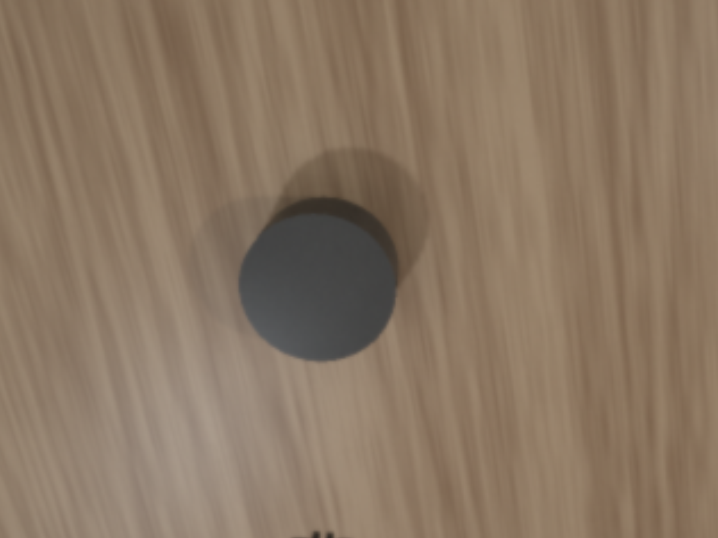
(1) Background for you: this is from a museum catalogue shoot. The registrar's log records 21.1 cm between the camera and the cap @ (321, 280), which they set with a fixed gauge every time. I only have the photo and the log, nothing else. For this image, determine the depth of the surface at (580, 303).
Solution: 22.7 cm.
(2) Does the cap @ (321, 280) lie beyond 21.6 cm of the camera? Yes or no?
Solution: No.
